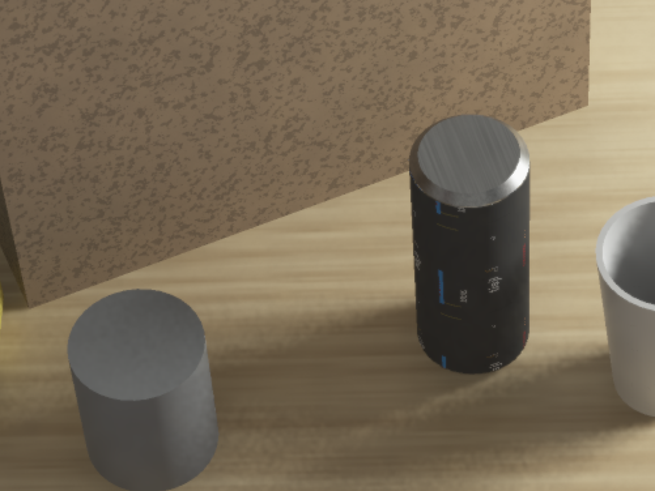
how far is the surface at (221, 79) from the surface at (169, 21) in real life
5cm

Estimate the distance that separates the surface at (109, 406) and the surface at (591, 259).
26cm

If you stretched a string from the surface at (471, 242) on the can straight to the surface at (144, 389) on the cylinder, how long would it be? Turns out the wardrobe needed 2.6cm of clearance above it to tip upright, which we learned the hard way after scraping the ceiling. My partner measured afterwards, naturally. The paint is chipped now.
16cm

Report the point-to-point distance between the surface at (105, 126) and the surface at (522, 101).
23cm

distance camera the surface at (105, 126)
136cm

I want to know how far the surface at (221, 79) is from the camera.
137cm

